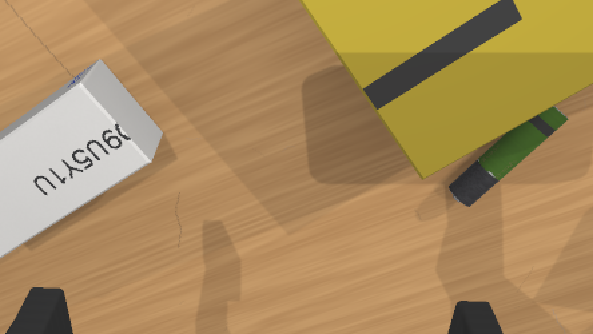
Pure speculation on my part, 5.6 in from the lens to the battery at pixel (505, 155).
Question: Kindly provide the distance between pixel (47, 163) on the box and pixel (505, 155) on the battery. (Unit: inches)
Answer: 6 in

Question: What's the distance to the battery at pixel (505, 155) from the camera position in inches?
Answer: 7.6 in

